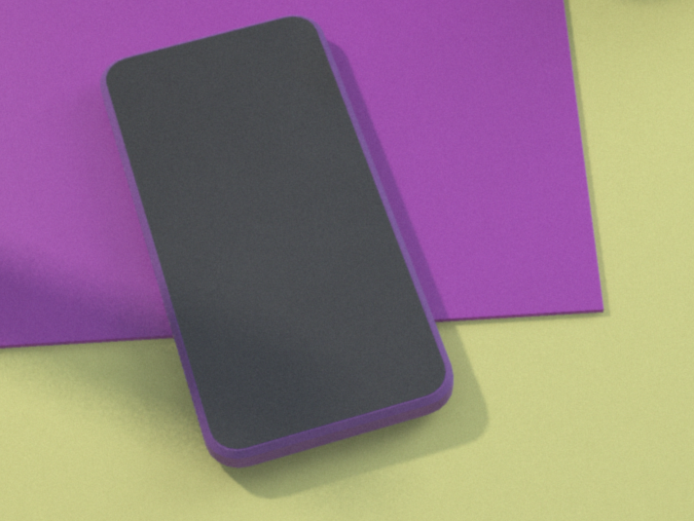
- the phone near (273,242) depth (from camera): 21.7 inches
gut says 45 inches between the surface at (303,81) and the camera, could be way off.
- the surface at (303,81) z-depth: 22.9 inches
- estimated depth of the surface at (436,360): 20.8 inches
